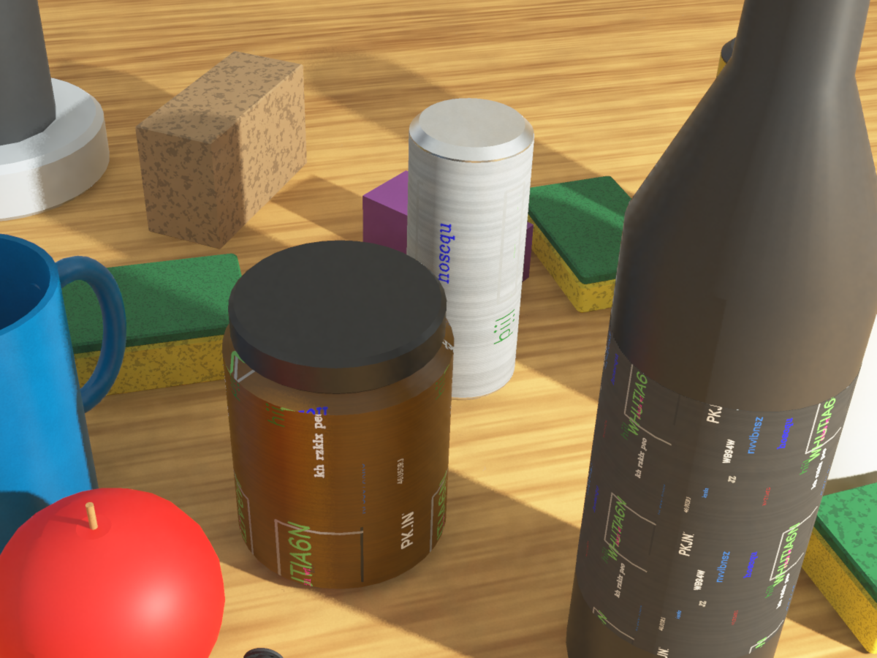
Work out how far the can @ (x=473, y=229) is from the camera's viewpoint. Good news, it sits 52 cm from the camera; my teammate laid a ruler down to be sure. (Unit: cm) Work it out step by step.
Distance = 52.0 cm, as given
Answer: 52.0 cm
